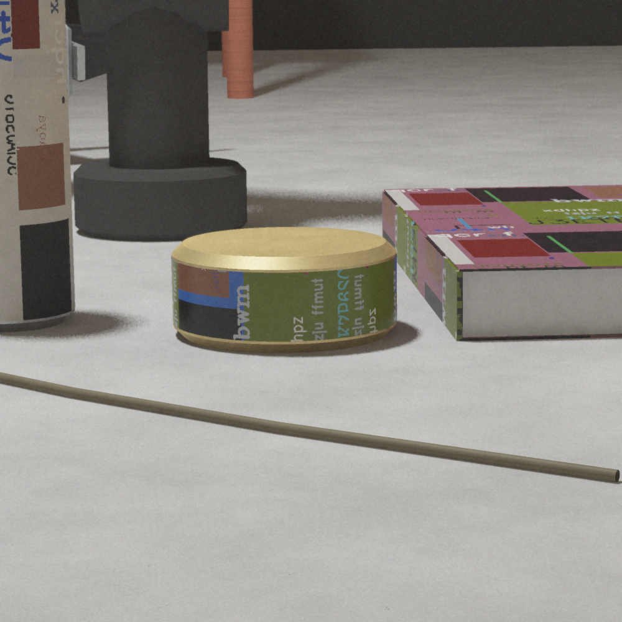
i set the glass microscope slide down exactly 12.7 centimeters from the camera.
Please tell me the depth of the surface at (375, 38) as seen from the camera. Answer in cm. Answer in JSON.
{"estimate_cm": 304.9}
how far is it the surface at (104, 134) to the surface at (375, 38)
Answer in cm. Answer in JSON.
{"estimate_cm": 156.2}
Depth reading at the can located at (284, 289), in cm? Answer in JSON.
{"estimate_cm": 65.9}
